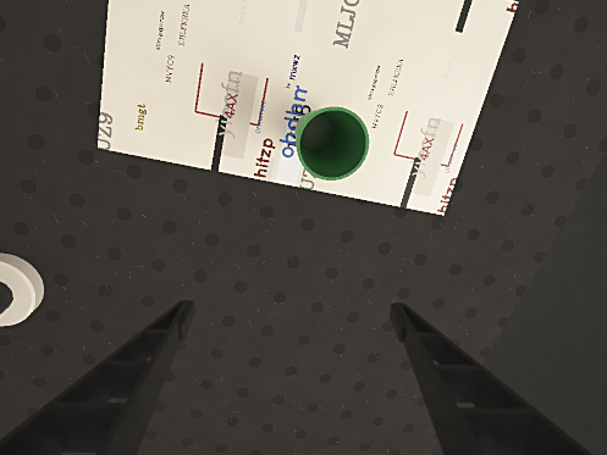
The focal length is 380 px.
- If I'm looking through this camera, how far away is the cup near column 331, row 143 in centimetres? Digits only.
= 43.8
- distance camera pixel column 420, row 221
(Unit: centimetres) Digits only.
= 50.6
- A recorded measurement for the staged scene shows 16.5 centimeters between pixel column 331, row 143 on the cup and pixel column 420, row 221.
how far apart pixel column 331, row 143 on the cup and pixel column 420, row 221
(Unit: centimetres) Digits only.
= 16.5
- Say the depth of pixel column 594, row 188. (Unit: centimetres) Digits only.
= 134.6
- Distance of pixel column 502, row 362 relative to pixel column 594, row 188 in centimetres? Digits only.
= 73.7
